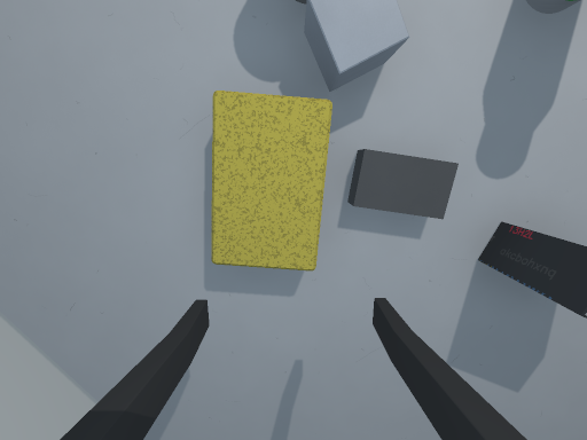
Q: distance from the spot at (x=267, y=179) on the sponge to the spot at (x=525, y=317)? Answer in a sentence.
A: The segment joining the spot at (x=267, y=179) on the sponge and the spot at (x=525, y=317) has a length of 253 millimeters.
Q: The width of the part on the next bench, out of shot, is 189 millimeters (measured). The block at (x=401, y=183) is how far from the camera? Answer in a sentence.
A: The camera sees the block at (x=401, y=183) at a depth of 185 millimeters.
